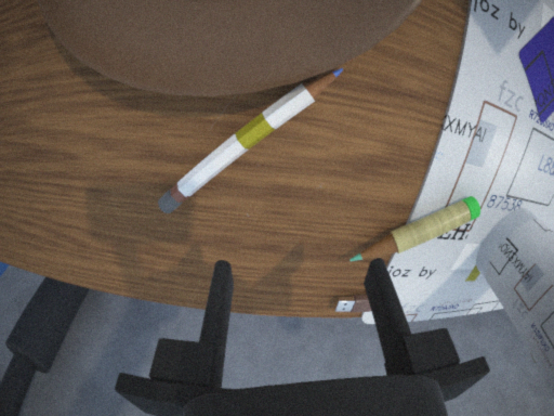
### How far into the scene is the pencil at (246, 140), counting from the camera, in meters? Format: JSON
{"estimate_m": 0.116}

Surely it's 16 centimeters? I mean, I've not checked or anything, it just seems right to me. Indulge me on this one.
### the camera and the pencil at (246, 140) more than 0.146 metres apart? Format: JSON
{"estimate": false}

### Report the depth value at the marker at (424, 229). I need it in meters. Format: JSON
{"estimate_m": 0.138}

